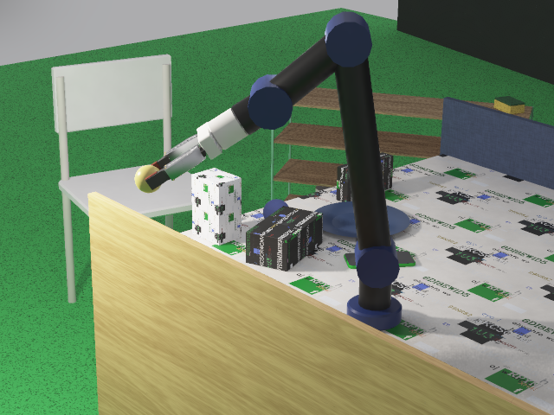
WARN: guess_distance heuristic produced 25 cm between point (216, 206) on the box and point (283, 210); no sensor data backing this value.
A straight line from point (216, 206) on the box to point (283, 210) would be 16 cm long.
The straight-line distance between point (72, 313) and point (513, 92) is 363 cm.
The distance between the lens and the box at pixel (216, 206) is 272 cm.
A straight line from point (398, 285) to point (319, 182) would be 154 cm long.
